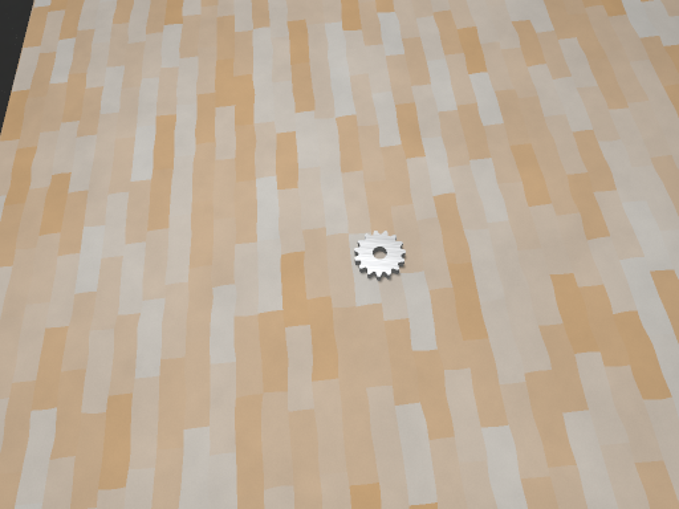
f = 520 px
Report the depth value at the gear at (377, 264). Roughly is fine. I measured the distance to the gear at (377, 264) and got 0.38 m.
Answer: 0.38 m
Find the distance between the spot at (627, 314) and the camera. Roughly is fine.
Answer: approx. 0.36 m
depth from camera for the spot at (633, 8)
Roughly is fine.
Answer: approx. 0.49 m
